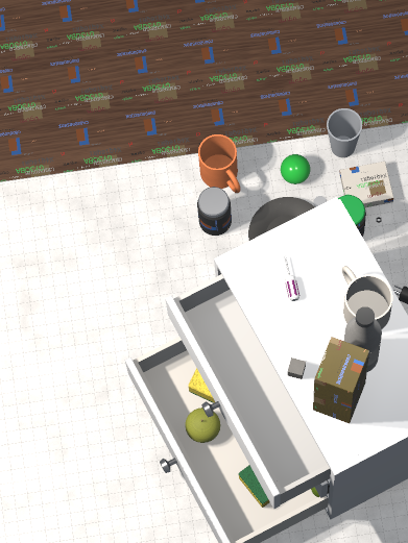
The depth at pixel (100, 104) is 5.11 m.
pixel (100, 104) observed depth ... 5.11 m
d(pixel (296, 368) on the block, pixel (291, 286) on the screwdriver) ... 0.15 m
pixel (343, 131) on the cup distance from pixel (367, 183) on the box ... 0.12 m
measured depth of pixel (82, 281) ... 4.19 m
